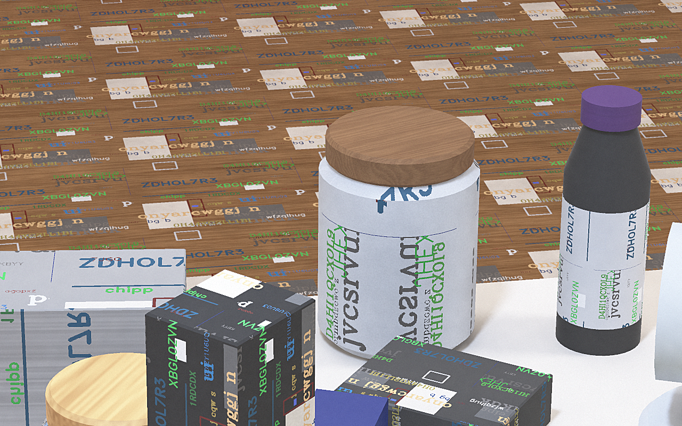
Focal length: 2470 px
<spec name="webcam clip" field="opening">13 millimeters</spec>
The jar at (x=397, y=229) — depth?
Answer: About 1214 millimeters.
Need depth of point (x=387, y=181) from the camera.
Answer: About 1207 millimeters.
